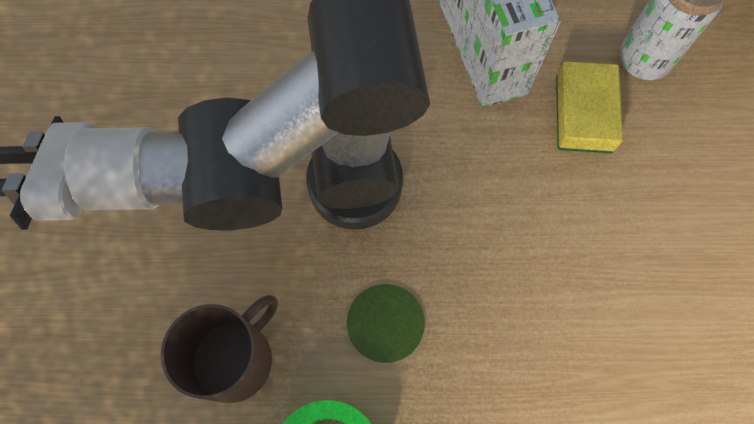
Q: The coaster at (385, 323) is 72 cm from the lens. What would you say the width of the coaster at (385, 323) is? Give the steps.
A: Distance from the camera: about 72.0 cm, as given
Edge pixels: (347, 323), (424, 323)
Size in the image = 424 - 347 = 77 px
Focal length: about 640 px
Physical size = distance from the camera * size in the image / focal length = 72.0 * 77 / 640 = 8.7 cm
